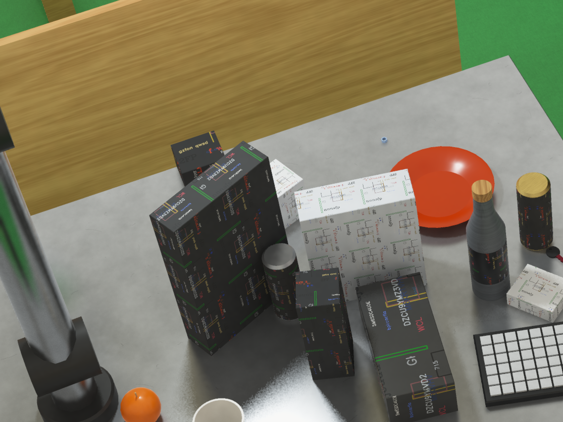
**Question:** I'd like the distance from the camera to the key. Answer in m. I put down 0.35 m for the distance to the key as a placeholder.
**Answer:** About 2.67 m

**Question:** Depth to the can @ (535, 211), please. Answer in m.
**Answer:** About 2.61 m

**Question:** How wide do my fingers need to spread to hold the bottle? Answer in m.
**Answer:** About 0.06 m

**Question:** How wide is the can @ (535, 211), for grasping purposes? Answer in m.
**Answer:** About 0.05 m

